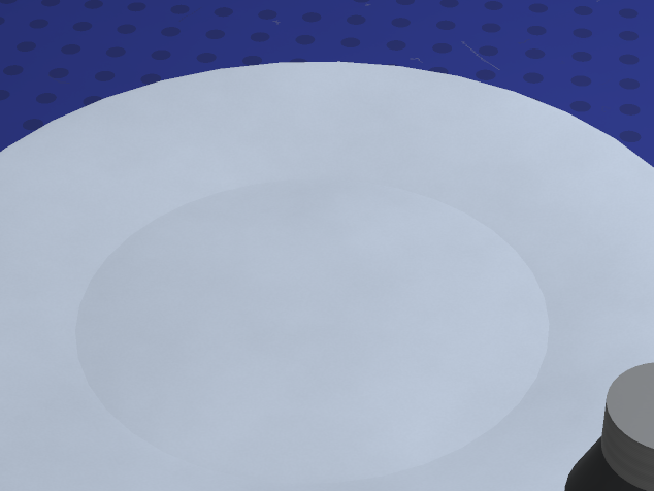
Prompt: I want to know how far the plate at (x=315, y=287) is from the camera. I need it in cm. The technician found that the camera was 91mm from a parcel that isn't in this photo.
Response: 55.8 cm

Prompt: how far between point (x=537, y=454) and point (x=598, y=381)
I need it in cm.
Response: 3.9 cm

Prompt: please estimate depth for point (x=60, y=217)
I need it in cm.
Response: 58 cm

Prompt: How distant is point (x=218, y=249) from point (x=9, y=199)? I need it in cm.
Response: 7.5 cm

